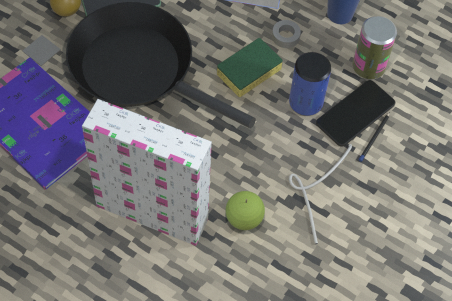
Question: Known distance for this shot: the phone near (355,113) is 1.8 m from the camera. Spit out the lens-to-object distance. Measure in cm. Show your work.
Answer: Distance = 180.0 cm, as given
No estimate is needed, so the answer is 180.0 cm.
